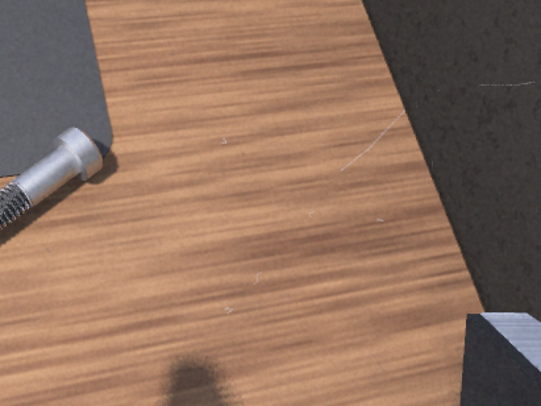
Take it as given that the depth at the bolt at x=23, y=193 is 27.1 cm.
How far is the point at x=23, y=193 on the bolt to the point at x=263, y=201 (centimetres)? 9.6 cm
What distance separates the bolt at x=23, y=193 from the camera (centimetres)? That's given as 27.1 cm.
